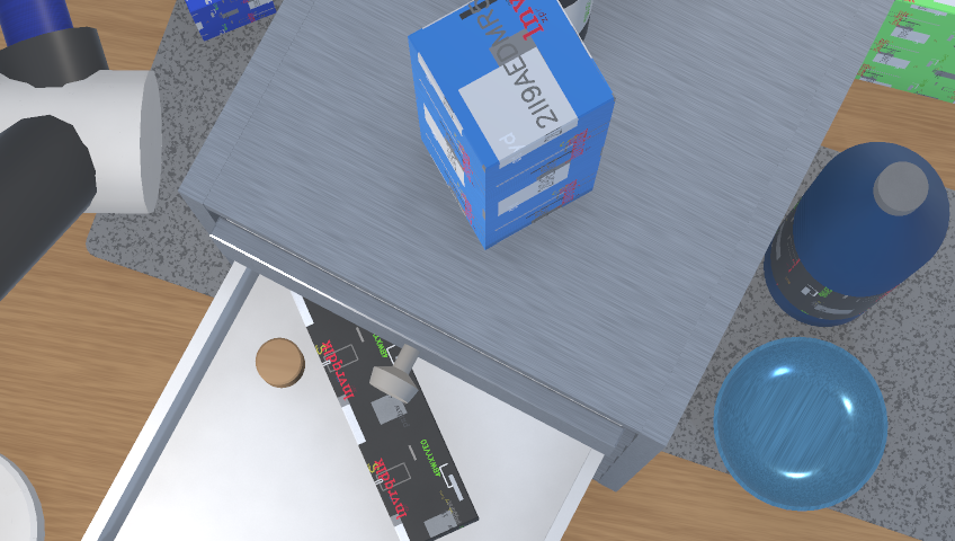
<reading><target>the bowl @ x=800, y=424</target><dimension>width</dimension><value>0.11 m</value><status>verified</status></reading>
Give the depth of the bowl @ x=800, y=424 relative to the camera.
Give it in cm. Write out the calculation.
True size = 11.0 cm (as stated)
Opposite edges: (738, 362), (861, 485)
Size in pixels = sqrt((861 - 738)**2 + (485 - 362)**2) = 174 px
Focal length ~ 2200 px
Depth = focal length * true size / size in pixels = 2200 * 11.0 / 174 = 139.1 cm
